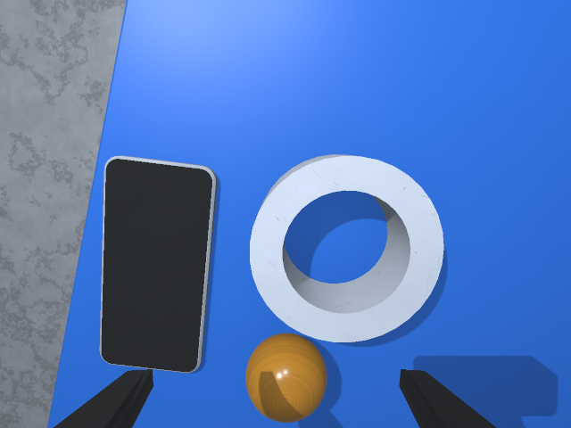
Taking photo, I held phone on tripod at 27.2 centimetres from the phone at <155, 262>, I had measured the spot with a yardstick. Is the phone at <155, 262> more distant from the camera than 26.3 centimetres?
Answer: yes
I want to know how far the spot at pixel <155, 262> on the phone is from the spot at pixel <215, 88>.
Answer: It comes to 14 centimetres.
